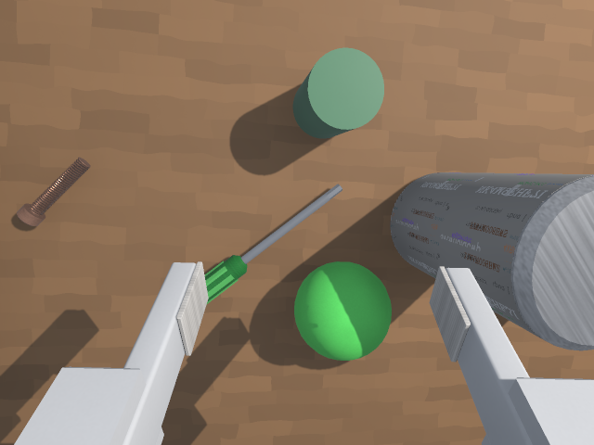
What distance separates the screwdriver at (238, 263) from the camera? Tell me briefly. Roughly 22.5 centimetres from the viewpoint.
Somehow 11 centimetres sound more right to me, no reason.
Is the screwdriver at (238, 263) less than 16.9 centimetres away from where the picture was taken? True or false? False
